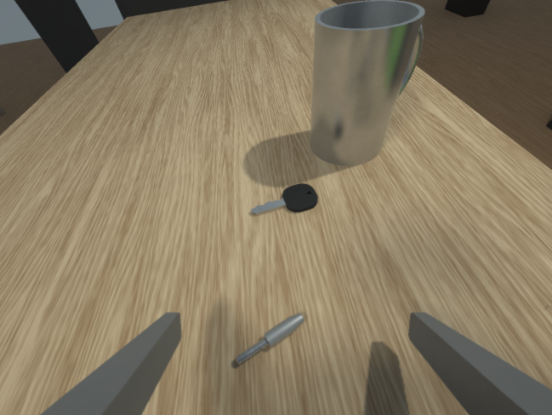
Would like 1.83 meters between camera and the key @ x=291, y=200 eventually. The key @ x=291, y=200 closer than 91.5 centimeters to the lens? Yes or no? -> yes
